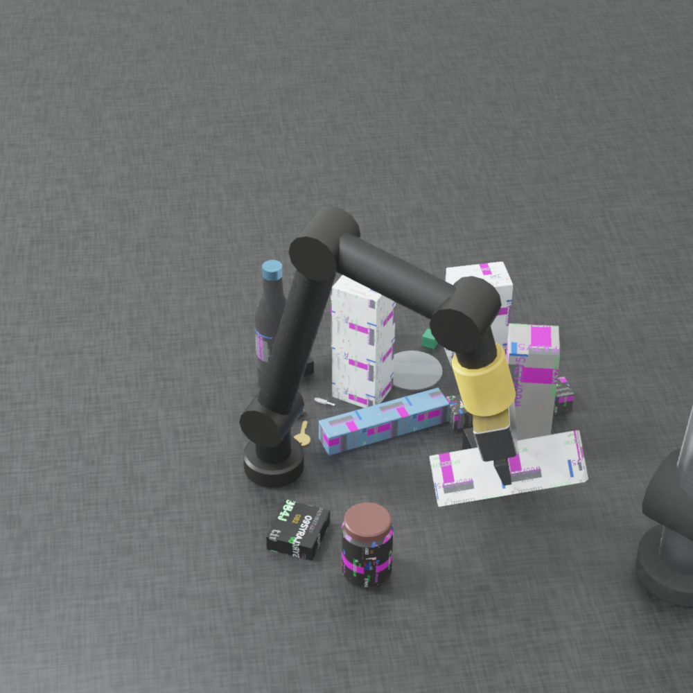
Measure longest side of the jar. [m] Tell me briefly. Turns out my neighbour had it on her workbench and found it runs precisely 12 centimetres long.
0.12 m, as you mentioned.

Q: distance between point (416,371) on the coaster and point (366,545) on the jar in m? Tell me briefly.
0.48 m

